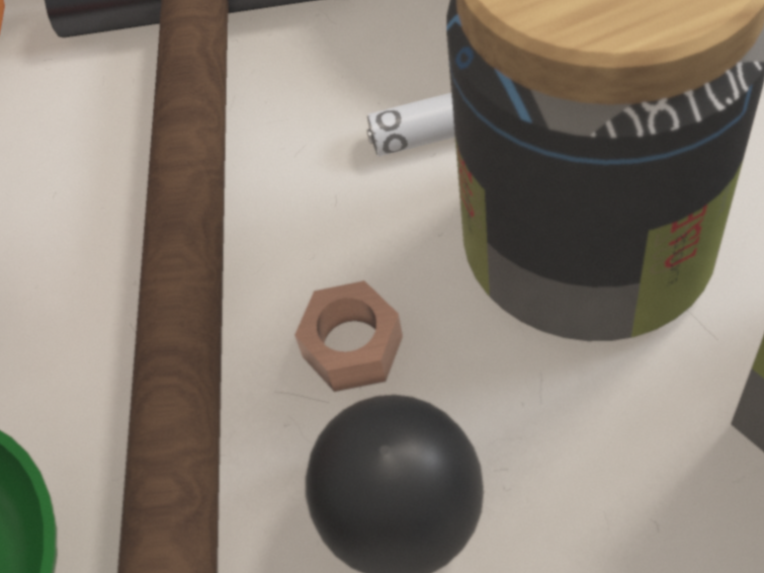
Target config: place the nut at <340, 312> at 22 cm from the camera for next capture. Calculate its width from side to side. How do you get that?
Depth ≈ 28.5 cm
Opposite edges: (299, 346), (400, 326)
Size in the image = √((400 - 299)² + (346 - 326)²) = 103 px
Focal length ≈ 1030 px
True size = depth × size in the image / focal length = 28.5 × 103 / 1030 = 2.9 cm
